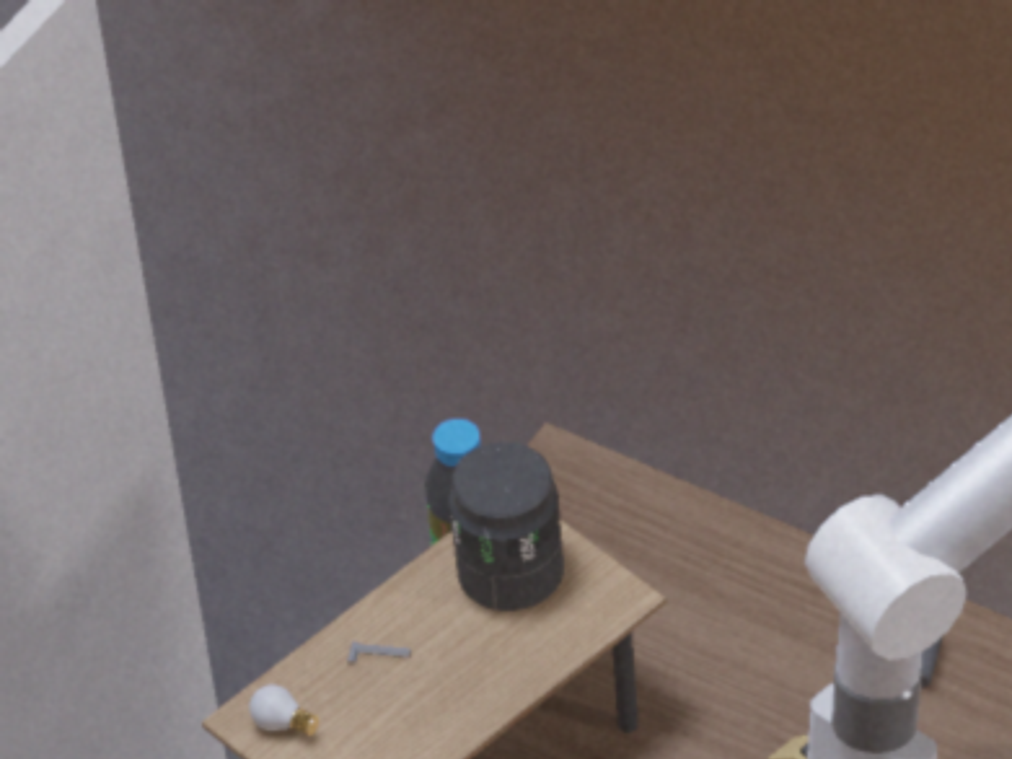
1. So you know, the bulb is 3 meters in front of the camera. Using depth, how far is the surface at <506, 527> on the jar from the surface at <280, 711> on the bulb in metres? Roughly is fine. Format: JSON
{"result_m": 0.2}
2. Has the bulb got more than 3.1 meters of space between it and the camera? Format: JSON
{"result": false}
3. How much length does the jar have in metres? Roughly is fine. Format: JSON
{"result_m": 0.1}
